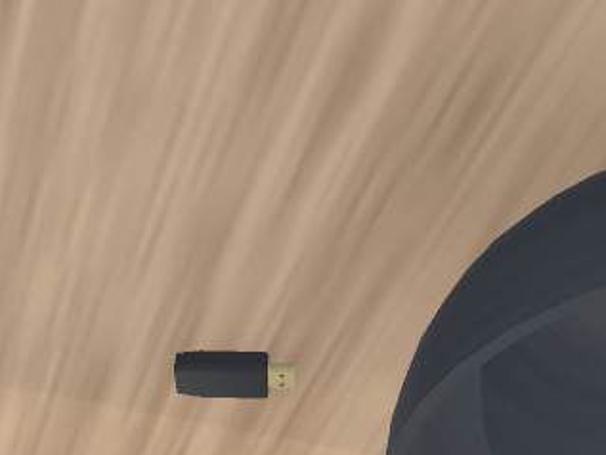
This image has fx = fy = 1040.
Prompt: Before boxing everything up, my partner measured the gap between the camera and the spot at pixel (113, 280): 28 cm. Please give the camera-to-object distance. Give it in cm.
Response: 28 centimeters

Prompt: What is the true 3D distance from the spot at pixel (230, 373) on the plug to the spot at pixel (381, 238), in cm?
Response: ~6.3 centimeters

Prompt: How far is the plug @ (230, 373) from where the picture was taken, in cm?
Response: ~29.5 centimeters

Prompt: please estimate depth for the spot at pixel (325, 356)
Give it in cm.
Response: ~29.9 centimeters

